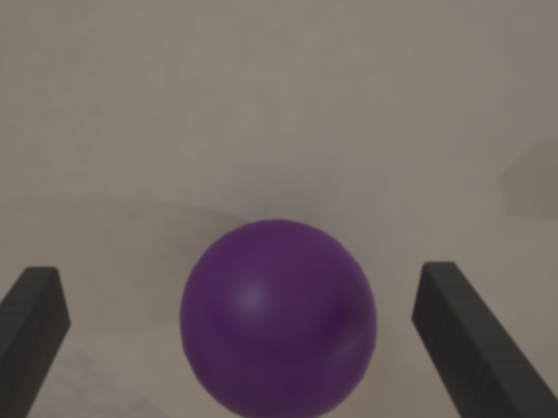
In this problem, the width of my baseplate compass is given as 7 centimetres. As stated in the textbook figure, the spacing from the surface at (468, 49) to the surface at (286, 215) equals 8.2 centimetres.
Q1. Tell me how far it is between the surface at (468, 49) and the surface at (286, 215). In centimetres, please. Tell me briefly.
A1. It comes to 8.2 centimetres.

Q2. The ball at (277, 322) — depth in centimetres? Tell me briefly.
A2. That's 11.6 centimetres.

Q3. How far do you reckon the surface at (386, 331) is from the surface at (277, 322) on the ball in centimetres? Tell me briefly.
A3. I get 9.5 centimetres.

